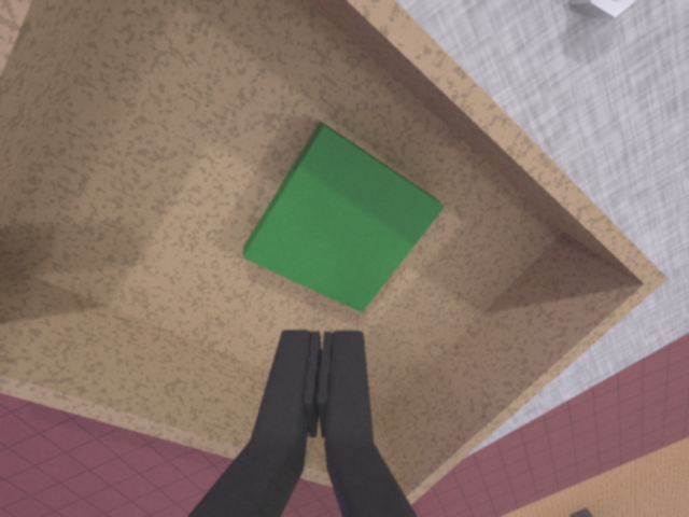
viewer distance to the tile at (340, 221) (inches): 5.7
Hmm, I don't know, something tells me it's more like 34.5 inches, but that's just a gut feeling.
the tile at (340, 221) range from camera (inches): 5.7
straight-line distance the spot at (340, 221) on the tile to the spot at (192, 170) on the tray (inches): 2.1
